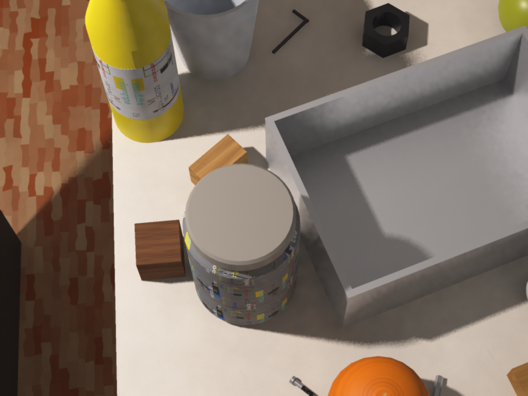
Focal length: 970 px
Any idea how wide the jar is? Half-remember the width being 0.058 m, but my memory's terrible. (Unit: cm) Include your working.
Depth ≈ 66.1 cm
Endpoints: (188, 256), (299, 231)
Size in the image = √((299 - 188)² + (256 - 231)²) = 114 px
Physical size = depth · size in the image / focal length = 66.1 · 114 / 970 = 7.8 cm
